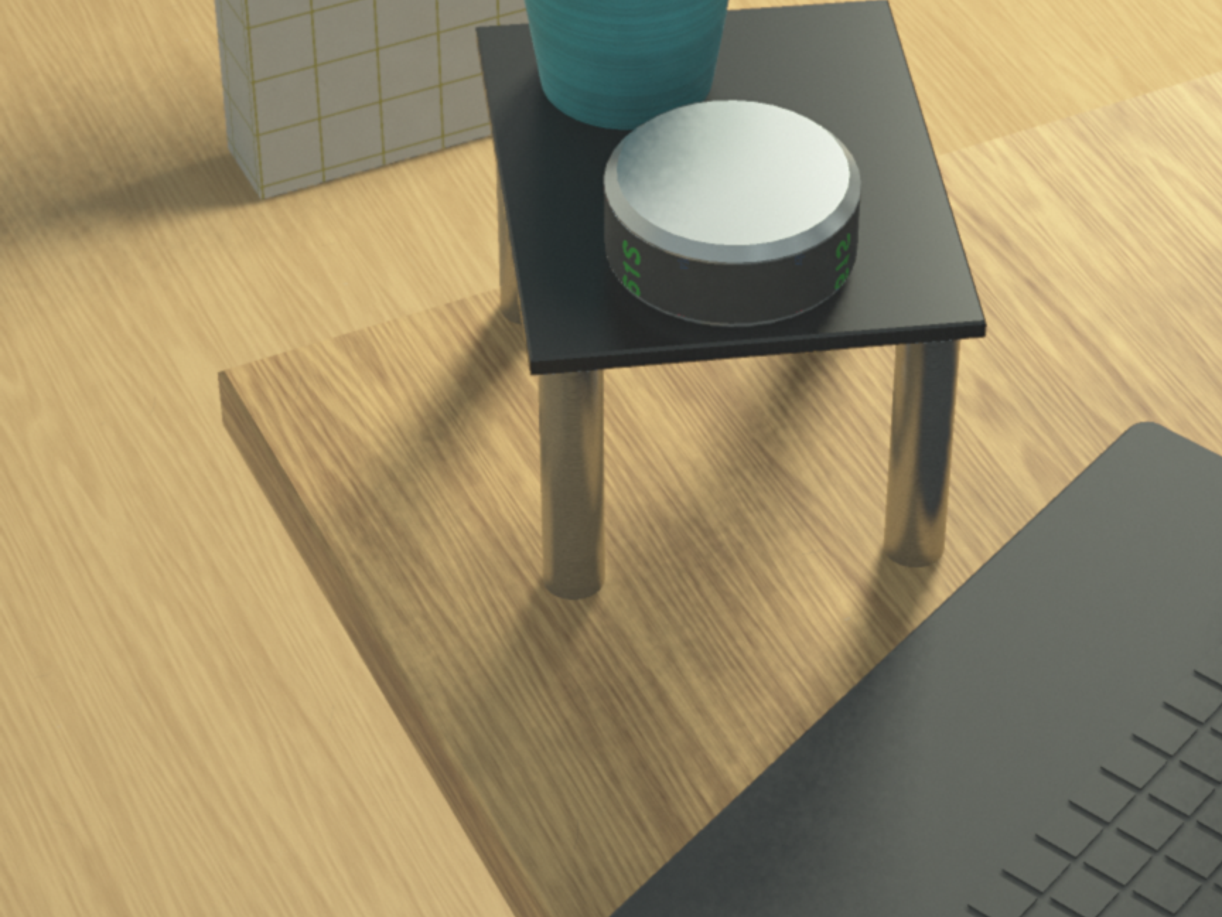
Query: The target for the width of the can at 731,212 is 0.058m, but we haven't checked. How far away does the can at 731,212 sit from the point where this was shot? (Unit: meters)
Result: 1.194
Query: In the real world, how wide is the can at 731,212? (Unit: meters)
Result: 0.083
